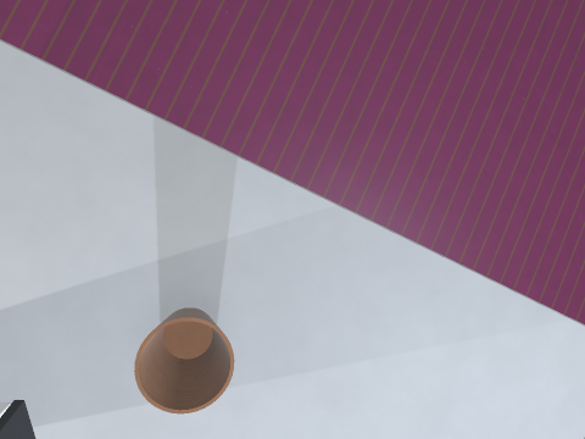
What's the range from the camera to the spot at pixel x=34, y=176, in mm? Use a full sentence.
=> The spot at pixel x=34, y=176 sits 437 millimetres from the camera.
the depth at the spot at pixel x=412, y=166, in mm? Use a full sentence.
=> The distance between the lens and the spot at pixel x=412, y=166 is 1399 millimetres.
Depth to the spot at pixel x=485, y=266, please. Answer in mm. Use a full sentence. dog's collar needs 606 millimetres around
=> Seen from the camera, the spot at pixel x=485, y=266 lies at a depth of 1451 millimetres.
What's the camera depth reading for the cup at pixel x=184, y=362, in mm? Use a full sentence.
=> The z-distance from the camera to the cup at pixel x=184, y=362 is 452 millimetres.
